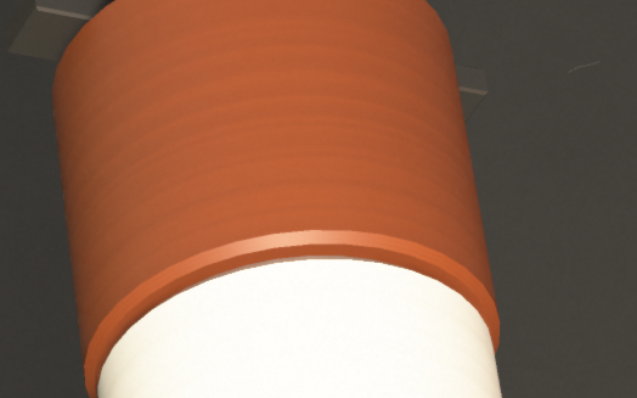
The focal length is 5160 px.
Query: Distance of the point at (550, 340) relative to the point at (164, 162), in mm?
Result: 1217 mm.
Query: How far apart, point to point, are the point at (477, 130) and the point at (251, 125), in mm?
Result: 1278 mm.
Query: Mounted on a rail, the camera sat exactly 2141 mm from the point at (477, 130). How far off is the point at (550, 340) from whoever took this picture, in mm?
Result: 2078 mm.
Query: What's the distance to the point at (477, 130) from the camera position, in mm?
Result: 2141 mm.
